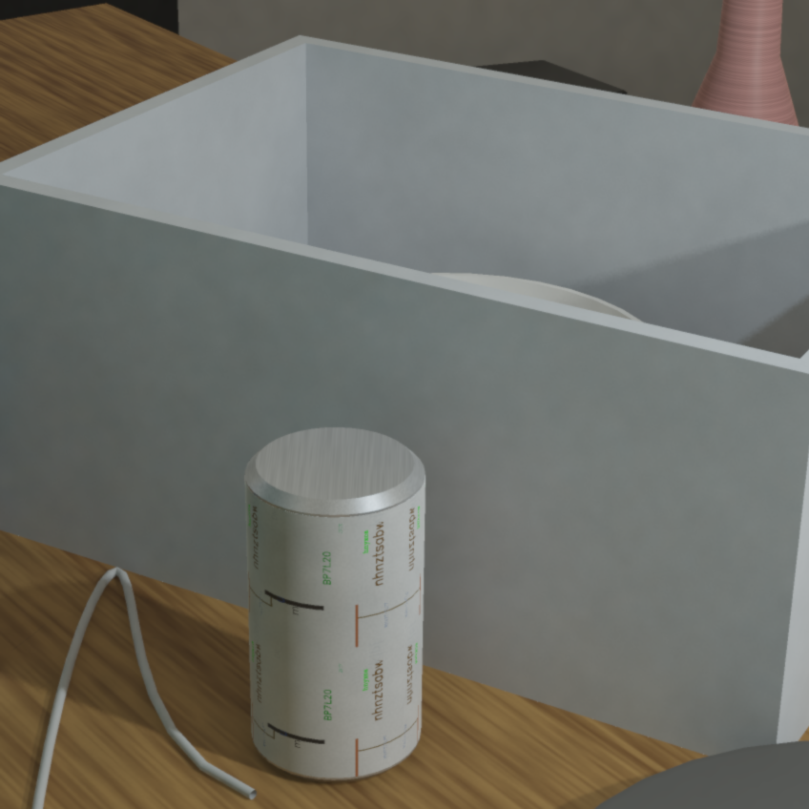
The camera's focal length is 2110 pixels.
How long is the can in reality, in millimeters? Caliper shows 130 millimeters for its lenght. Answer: 130 millimeters
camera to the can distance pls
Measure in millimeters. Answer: around 740 millimeters
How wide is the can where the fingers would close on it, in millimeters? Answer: around 63 millimeters
